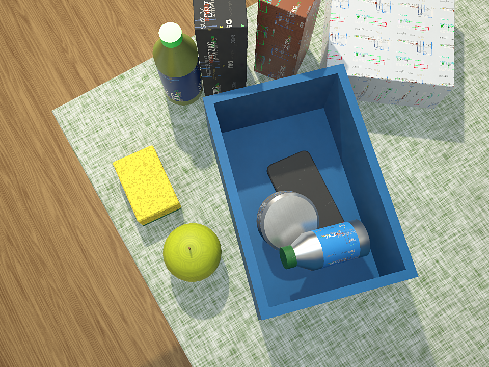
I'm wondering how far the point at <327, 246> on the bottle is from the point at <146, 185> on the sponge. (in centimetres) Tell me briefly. roughly 27.2 cm
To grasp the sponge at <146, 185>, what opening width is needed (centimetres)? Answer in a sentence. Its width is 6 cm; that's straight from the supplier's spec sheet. It's 6 cm, as stated.
